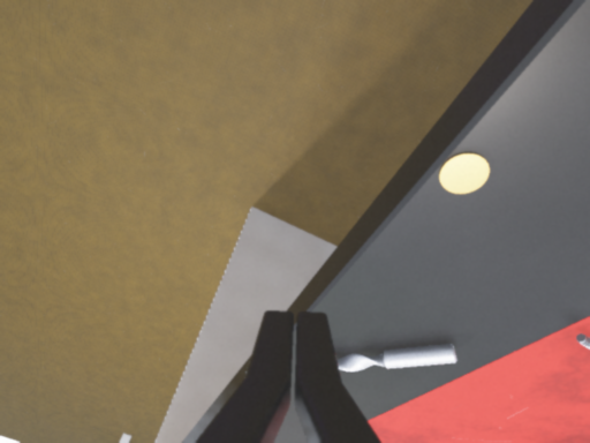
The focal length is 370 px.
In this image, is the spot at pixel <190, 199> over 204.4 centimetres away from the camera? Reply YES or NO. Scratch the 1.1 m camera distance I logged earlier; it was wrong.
NO
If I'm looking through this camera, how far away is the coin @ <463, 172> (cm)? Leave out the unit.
14.4
